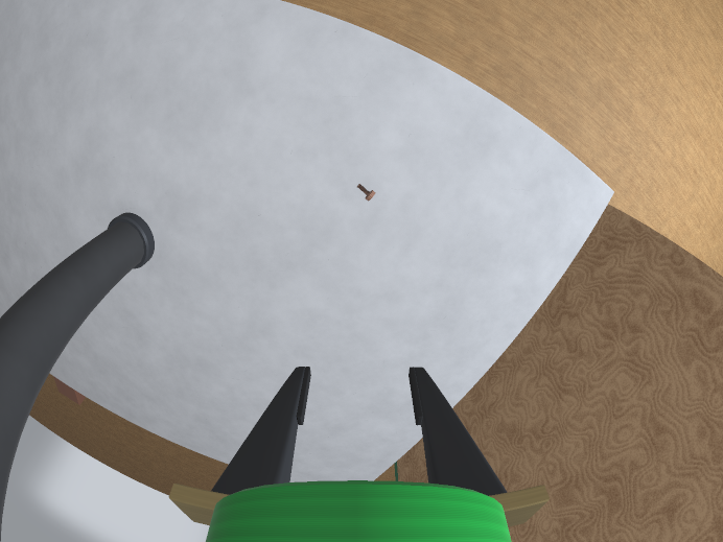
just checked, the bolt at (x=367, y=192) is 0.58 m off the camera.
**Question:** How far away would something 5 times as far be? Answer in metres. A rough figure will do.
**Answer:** That comes to 2.9 m.

